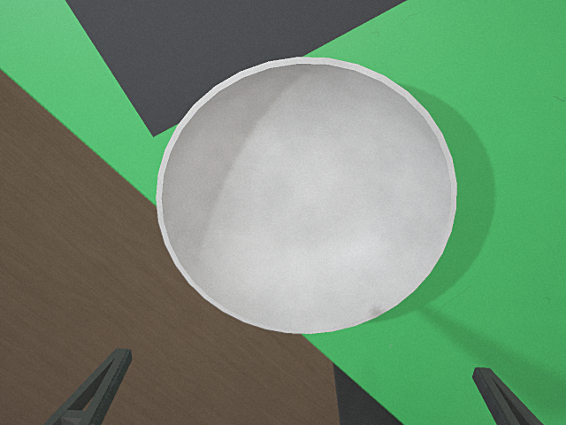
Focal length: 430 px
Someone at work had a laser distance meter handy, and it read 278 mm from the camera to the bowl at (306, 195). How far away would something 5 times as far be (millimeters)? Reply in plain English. That comes to 1390 mm.
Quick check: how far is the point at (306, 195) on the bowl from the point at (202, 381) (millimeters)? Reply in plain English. The distance from the point at (306, 195) on the bowl to the point at (202, 381) is 1295 mm.
